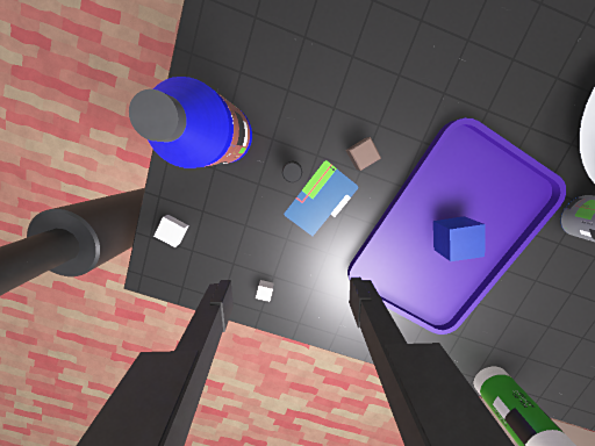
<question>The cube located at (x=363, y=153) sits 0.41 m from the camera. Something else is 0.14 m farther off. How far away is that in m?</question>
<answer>0.55 m.</answer>
